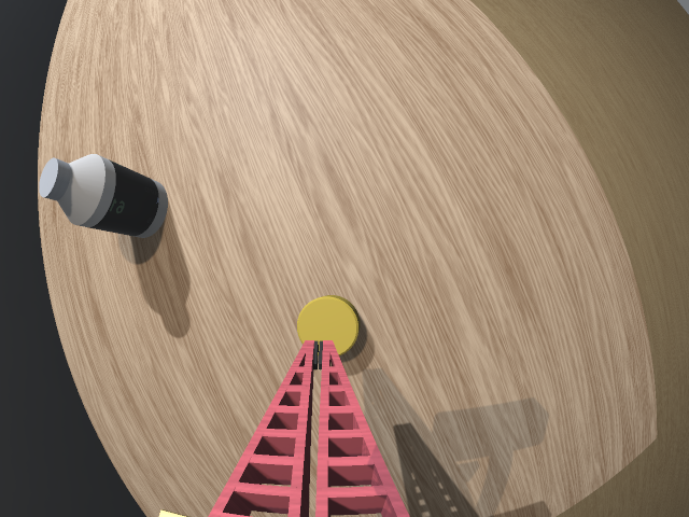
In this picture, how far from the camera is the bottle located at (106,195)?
Approximately 18.4 cm
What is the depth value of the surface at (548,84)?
Approximately 111.5 cm
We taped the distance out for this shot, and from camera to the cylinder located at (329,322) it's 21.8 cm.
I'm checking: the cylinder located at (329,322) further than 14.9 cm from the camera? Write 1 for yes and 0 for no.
1
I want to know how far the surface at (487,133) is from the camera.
Approximately 23.9 cm
